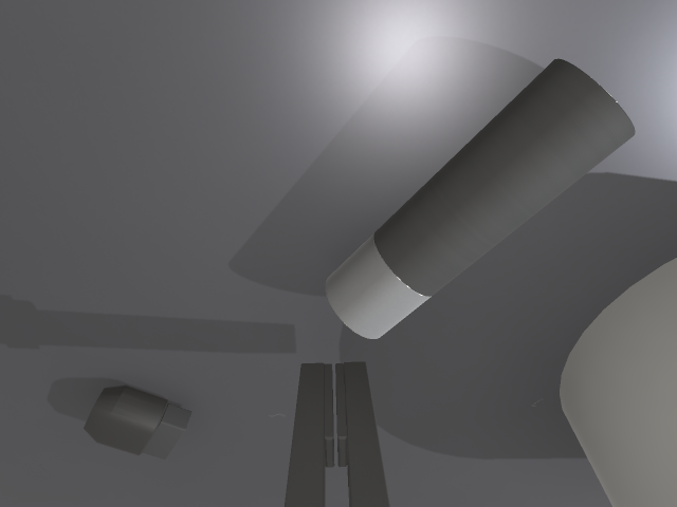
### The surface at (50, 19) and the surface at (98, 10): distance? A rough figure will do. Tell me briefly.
~1 centimetre

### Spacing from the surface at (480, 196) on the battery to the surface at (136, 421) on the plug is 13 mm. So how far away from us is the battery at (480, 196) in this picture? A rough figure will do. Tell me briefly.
Maybe 8 centimetres.

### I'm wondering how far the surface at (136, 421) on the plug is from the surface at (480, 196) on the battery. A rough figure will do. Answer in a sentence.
I think there's been a mix-up: it looks like 13 centimetres, not 13 mm.

